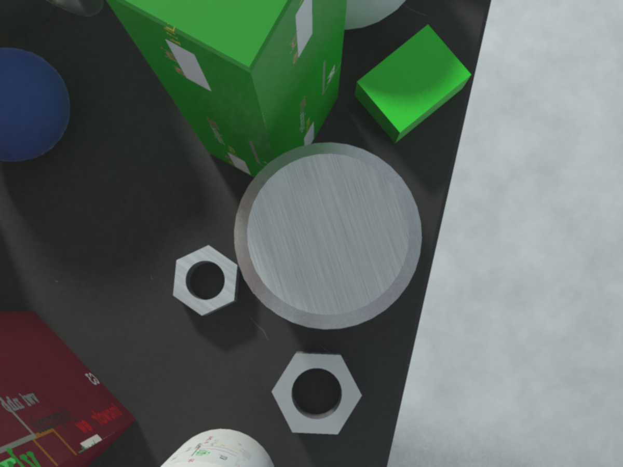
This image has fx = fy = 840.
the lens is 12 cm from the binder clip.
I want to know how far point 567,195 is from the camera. That's 99.5 cm.
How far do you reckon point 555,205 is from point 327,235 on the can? About 81.2 cm, straight-line.
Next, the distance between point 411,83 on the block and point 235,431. ~16.5 cm
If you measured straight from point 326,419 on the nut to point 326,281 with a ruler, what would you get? 12.8 cm or so.
